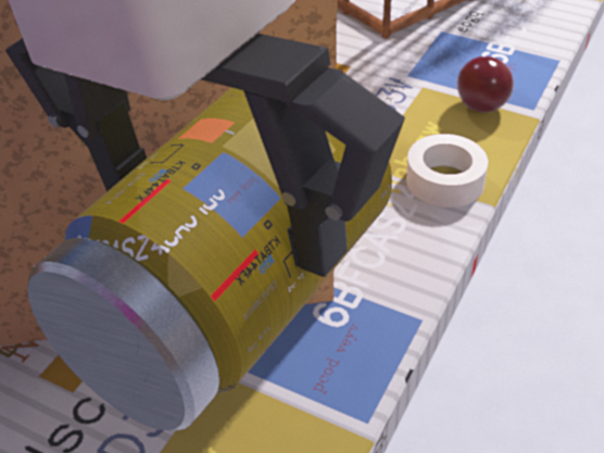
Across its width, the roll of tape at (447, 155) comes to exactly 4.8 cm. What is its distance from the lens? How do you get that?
Physical size ≈ 4.8 cm (as stated)
Endpoints: (408, 168), (485, 173)
Size in pixels = √((485 − 408)² + (173 − 168)²) = 77 px
Focal length ≈ 900 px
Distance = focal length × physical size ÷ size in pixels = 900 × 4.8 ÷ 77 = 56.1 cm
